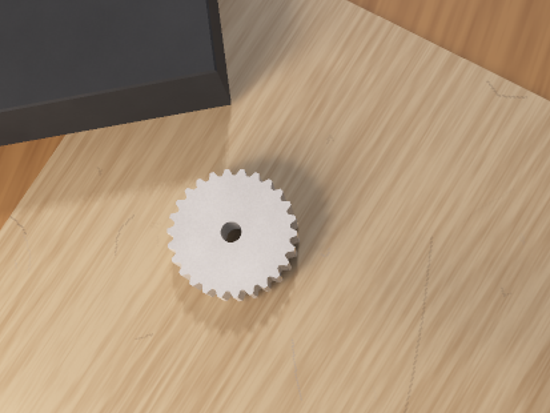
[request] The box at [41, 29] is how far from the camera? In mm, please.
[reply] 252 millimeters.
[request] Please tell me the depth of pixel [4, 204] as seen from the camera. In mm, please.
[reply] 271 millimeters.
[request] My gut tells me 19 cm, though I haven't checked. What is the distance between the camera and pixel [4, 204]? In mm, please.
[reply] 271 millimeters.
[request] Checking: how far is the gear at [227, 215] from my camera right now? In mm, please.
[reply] 246 millimeters.
